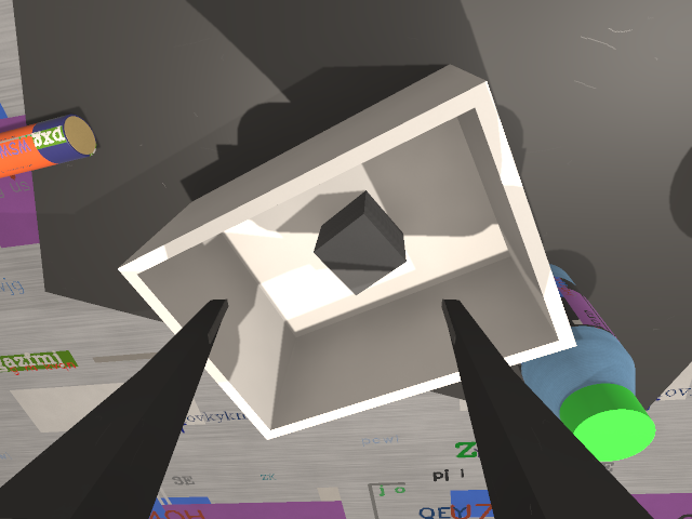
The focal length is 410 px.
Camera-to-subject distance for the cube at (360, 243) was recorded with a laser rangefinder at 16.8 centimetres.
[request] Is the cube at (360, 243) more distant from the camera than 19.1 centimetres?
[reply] No
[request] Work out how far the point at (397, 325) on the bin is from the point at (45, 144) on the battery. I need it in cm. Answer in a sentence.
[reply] I get 17 centimetres.
